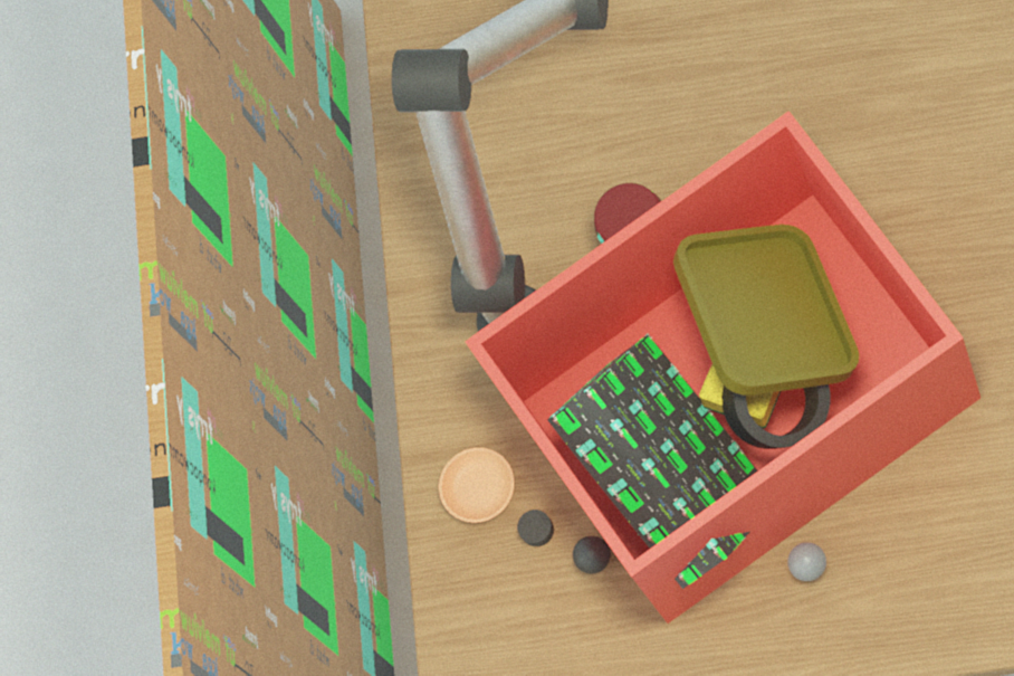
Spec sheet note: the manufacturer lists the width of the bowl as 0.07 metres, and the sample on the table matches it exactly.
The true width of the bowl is 0.07 metres.
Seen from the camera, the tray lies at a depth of 3.3 metres.
